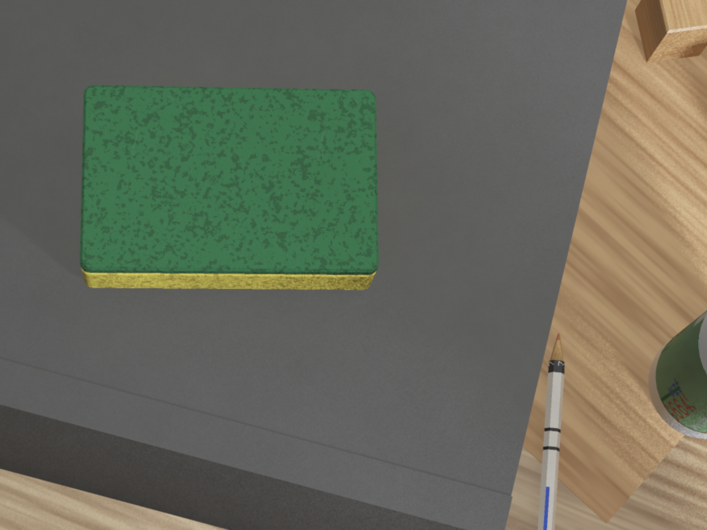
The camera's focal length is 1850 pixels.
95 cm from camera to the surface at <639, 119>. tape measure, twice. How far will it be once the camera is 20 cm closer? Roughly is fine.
75 cm

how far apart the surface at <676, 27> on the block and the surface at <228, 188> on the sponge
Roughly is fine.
33 cm

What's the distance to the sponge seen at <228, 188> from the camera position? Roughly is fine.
67 cm

